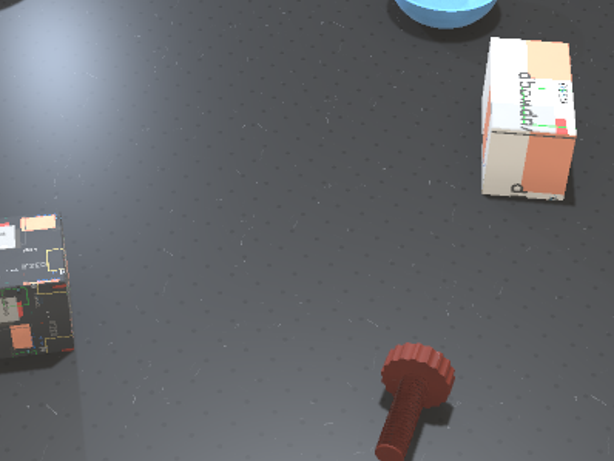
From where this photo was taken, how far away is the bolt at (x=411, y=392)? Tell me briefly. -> Somewhere near 0.904 m.
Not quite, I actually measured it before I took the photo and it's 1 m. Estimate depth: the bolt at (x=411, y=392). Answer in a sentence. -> I'll go with the given 1 m.
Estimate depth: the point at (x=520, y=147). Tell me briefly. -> 1.17 m from the camera.
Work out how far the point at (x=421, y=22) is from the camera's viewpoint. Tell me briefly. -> 1.373 m.
